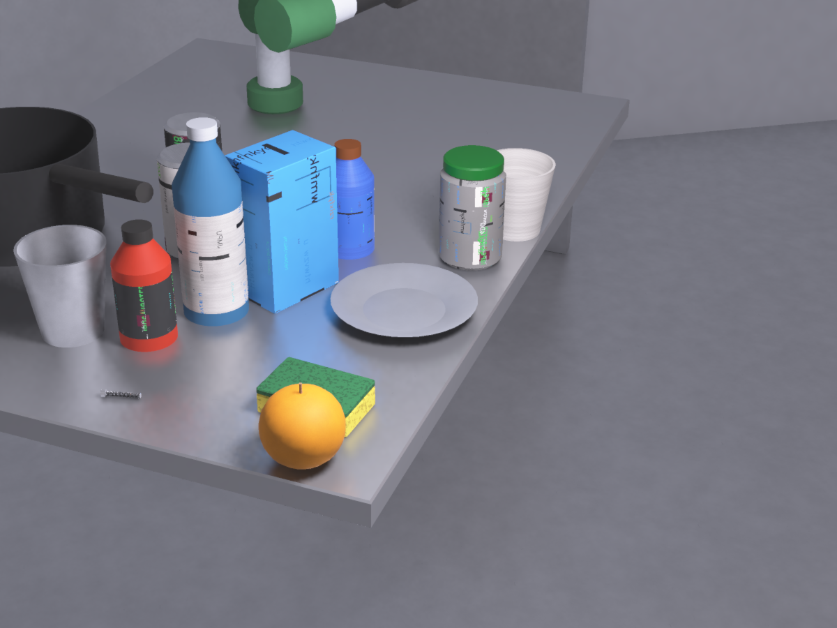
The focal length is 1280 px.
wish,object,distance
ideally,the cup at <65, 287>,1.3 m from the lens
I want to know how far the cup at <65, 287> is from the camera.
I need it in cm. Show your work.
Physical size ~ 12.6 cm
Endpoints: (59, 225), (59, 347)
Apparent size = 347 - 225 = 122 px
Depth = focal length * physical size / apparent size = 1280 * 12.6 / 122 = 132.2 cm
